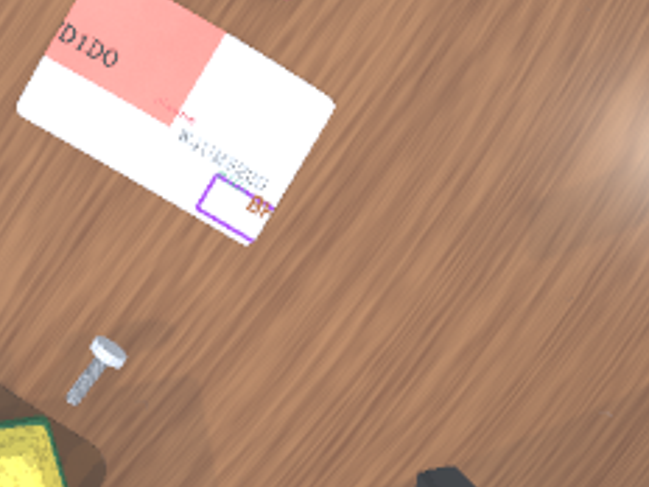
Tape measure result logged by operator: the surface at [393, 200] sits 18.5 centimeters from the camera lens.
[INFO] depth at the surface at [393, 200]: 18.5 centimeters
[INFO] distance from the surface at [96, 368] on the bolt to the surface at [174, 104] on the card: 7.2 centimeters
